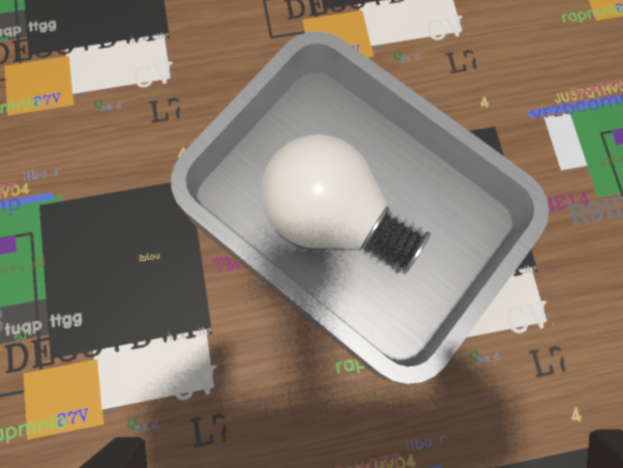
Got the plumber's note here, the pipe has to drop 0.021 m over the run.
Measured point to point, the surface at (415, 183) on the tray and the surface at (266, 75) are 0.103 m apart.
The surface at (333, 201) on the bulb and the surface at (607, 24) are 0.23 m apart.
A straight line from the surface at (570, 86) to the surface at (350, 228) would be 0.179 m long.
